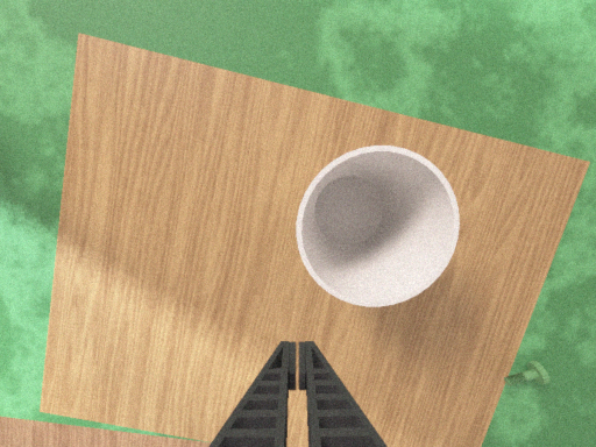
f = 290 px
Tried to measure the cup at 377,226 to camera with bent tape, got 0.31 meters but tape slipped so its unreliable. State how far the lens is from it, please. 0.249 meters
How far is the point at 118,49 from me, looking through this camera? 0.226 meters
